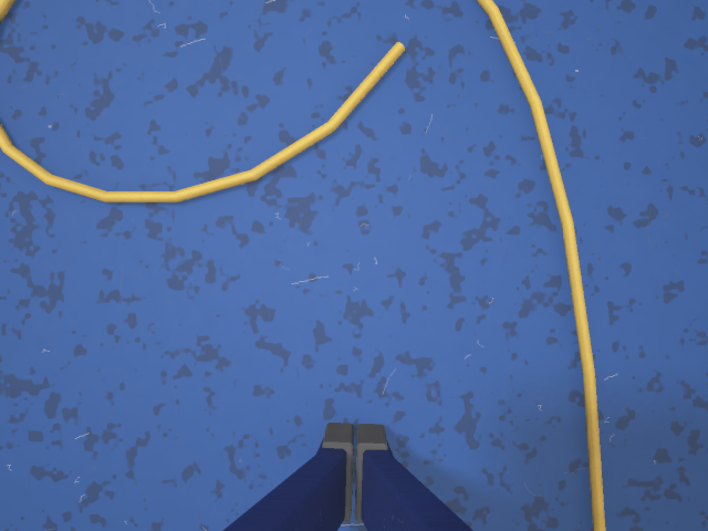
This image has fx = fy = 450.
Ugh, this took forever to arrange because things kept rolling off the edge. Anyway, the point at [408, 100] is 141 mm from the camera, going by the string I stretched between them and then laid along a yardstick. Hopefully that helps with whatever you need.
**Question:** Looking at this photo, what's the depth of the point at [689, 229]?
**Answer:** 141 mm

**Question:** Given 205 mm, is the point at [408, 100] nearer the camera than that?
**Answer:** yes

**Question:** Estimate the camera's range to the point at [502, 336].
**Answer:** 141 mm

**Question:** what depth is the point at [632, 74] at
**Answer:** 142 mm

